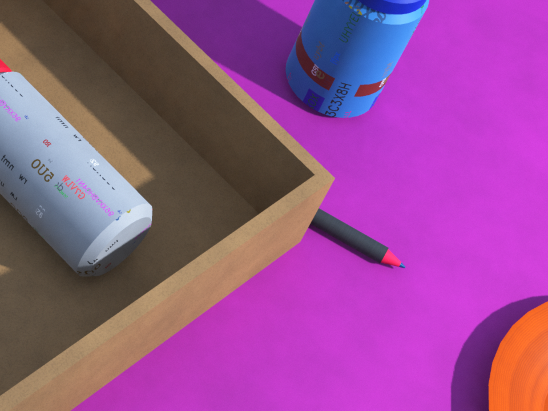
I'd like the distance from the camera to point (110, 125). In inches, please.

Approximately 42.9 inches

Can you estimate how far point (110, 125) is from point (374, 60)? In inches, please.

Approximately 7.4 inches

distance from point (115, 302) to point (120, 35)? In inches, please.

Approximately 7.8 inches

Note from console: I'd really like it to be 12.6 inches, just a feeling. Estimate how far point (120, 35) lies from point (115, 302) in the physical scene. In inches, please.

Approximately 7.8 inches

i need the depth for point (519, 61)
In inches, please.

Approximately 49.3 inches

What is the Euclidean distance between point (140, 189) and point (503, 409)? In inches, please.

Approximately 11.1 inches

